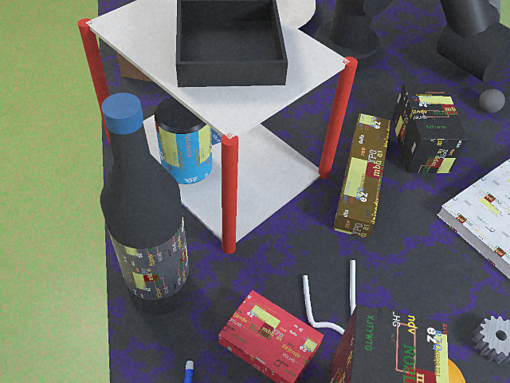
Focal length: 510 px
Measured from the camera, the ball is 83.5cm away.
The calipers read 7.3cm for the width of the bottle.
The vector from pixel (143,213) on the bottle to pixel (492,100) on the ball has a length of 63.6cm.
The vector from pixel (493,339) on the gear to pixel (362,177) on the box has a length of 25.9cm.
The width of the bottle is 7.3cm.
